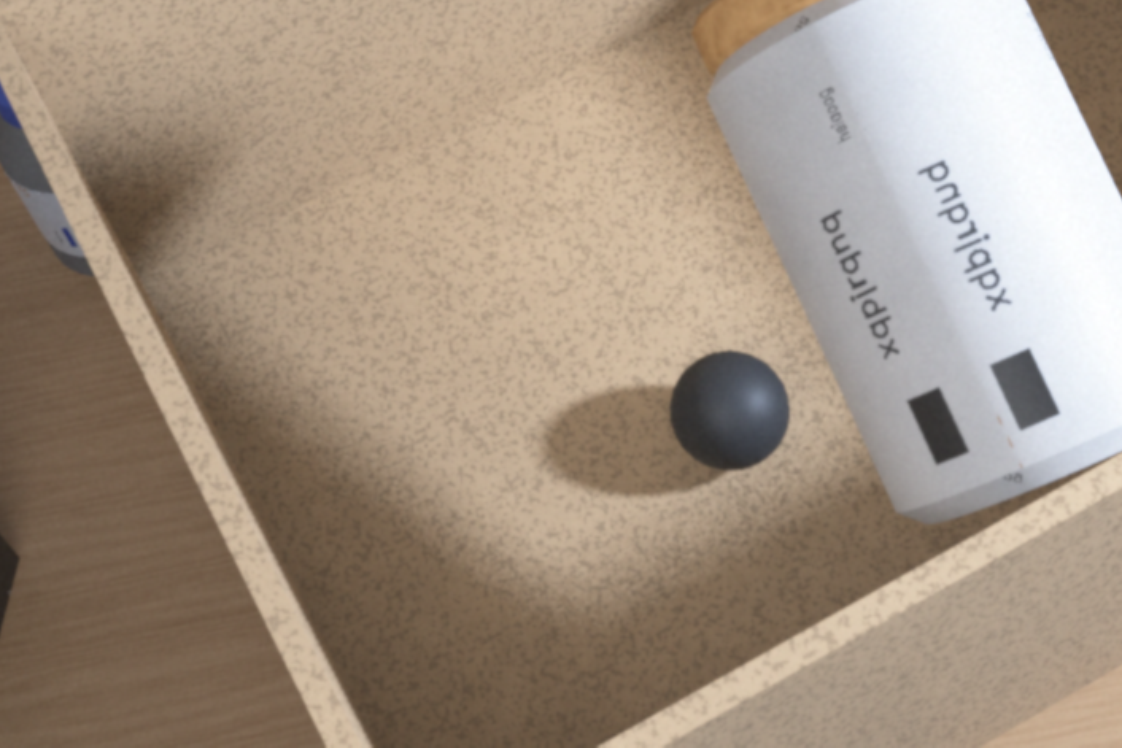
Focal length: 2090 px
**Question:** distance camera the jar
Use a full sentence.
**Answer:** The jar is at a depth of 51.4 centimeters.

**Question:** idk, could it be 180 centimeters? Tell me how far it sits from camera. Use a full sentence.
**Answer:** Relative to the camera, the jar sits at a depth of 51.4 centimeters.

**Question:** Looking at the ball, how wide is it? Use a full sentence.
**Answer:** For the ball, the width is 3.9 centimeters.

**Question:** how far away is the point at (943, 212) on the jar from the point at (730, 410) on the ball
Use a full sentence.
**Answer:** From the point at (730, 410) on the ball to the point at (943, 212) on the jar it is 17.5 centimeters.

